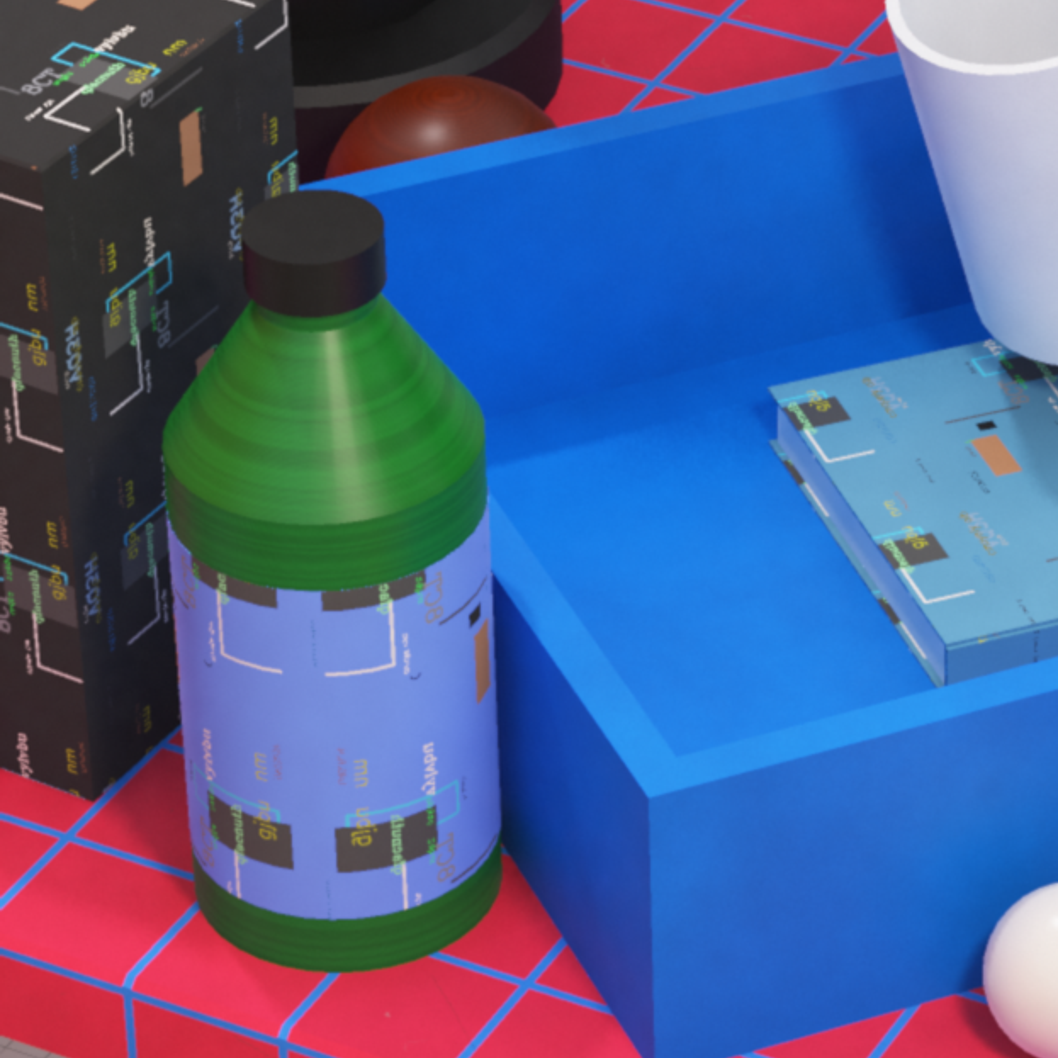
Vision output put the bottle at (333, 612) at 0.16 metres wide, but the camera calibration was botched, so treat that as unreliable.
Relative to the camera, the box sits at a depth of 1.36 metres.
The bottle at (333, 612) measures 0.07 metres across.
